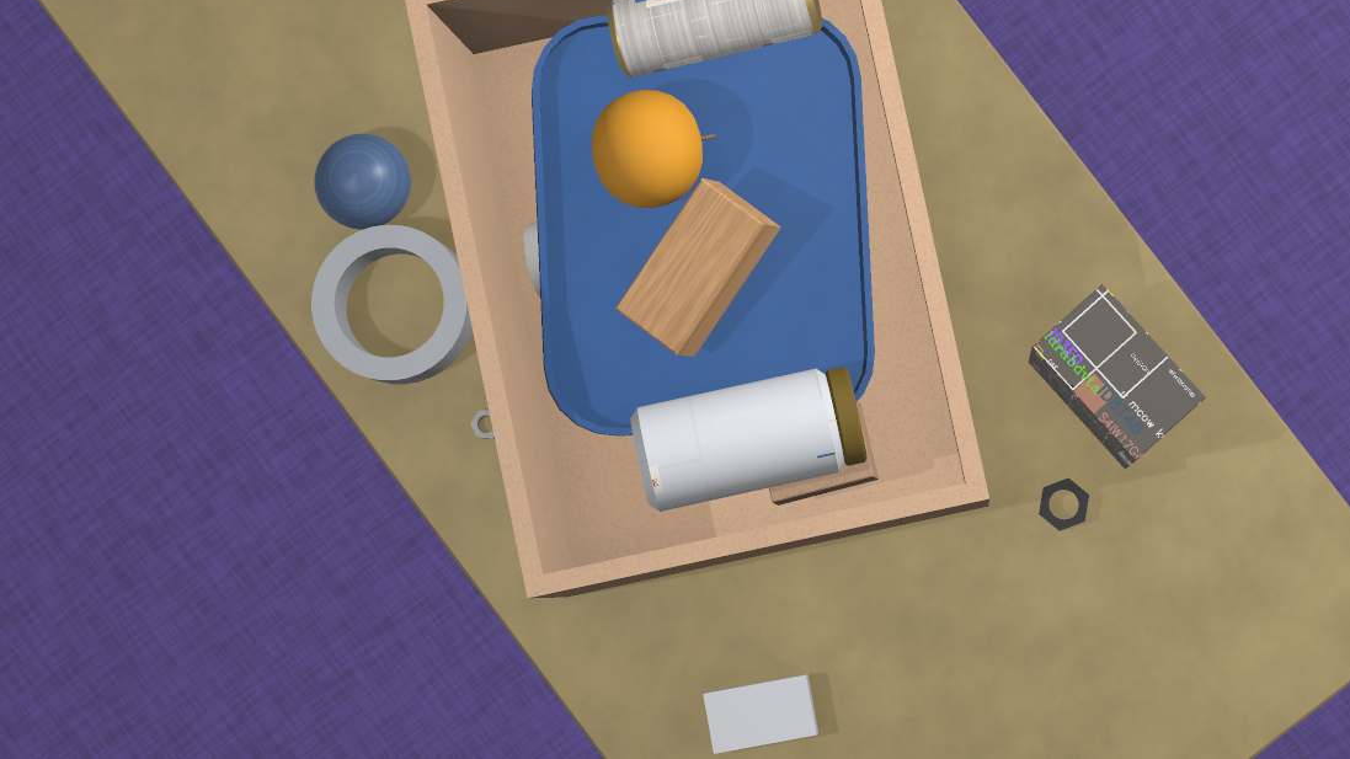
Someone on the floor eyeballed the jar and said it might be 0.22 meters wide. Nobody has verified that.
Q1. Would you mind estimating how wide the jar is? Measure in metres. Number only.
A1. 0.07

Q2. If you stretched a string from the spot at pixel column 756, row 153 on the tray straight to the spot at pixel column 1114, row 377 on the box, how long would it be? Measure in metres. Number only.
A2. 0.29

